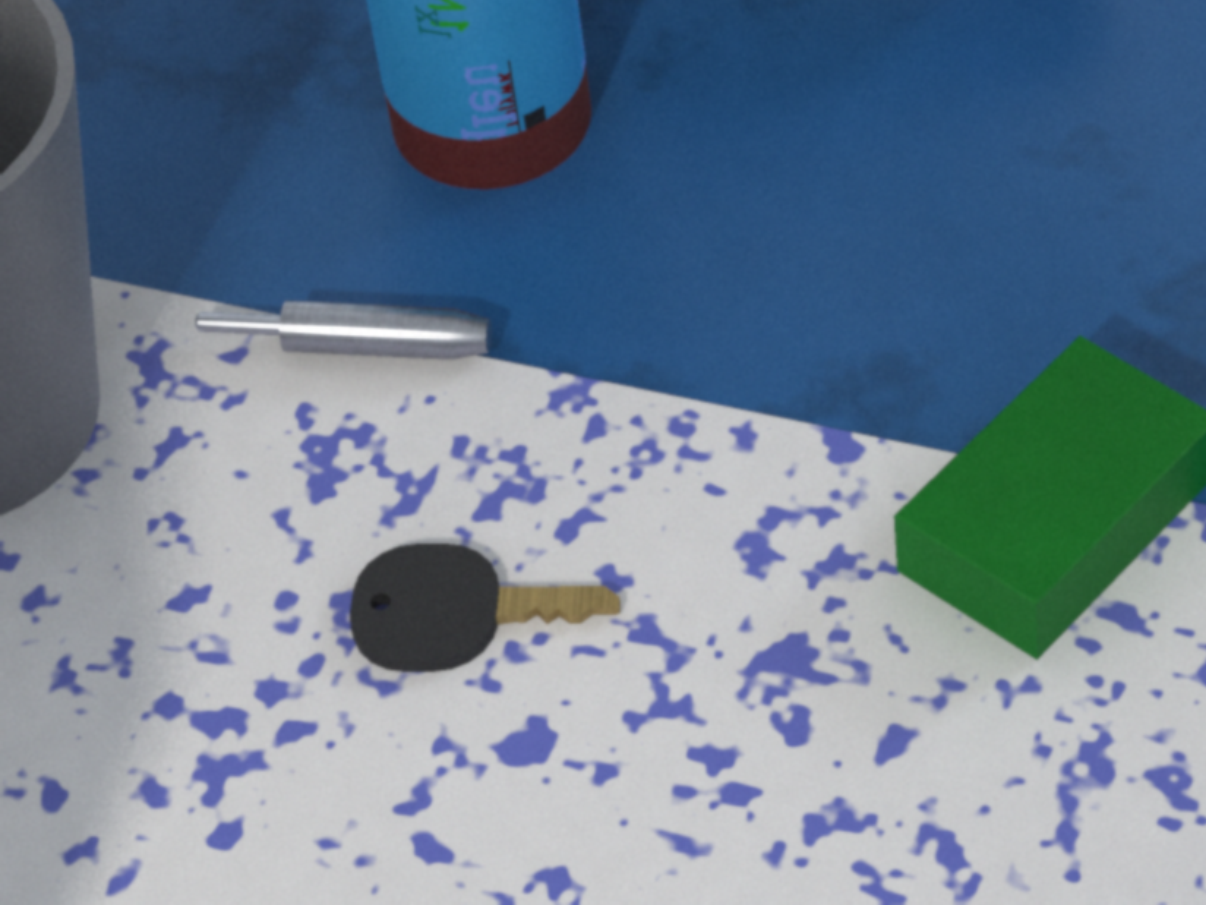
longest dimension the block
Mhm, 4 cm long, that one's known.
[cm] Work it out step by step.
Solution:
Actual size ≈ 4.0 cm, as given
No estimate is needed, so the answer is 4.0 cm.
